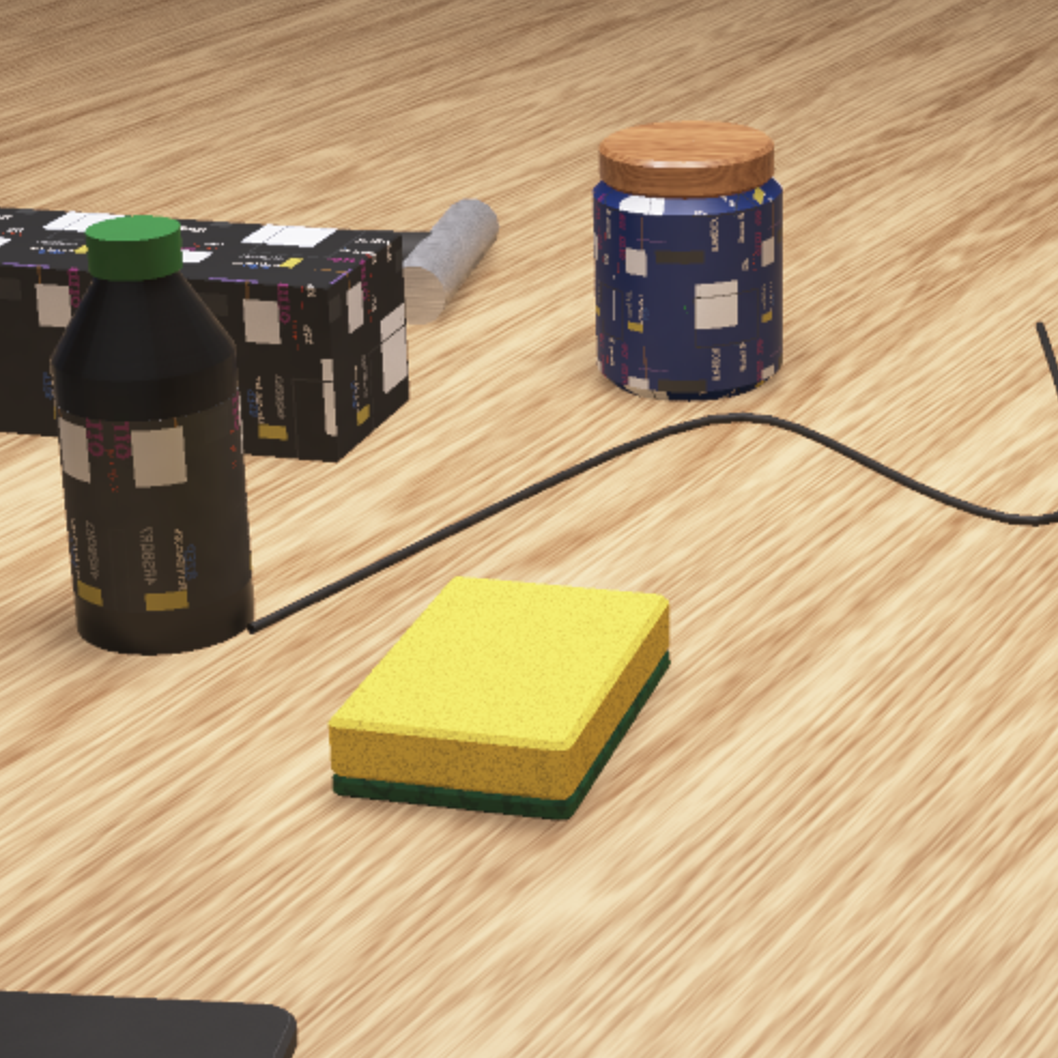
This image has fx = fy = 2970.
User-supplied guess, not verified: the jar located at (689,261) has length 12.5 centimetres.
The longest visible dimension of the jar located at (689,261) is 11.2 centimetres.
